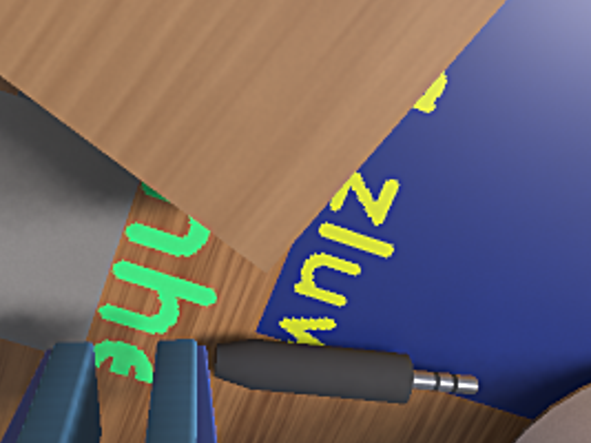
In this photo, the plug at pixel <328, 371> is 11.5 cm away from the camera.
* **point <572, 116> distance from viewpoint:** 11.5 cm
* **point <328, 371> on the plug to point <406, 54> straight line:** 5.5 cm
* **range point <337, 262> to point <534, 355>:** 3.8 cm
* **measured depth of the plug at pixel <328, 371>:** 11.5 cm
